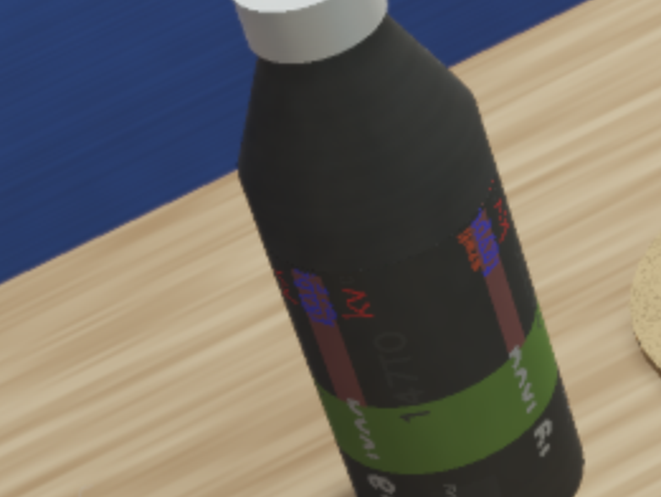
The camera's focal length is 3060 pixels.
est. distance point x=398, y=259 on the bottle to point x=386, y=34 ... 4.7 centimeters.
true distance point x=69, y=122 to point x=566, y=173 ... 29.3 centimeters.
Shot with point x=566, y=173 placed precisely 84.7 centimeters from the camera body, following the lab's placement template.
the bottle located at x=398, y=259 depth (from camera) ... 68.1 centimeters.
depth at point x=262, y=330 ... 83 centimeters.
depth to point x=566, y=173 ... 84.7 centimeters.
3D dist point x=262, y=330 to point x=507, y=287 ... 14 centimeters.
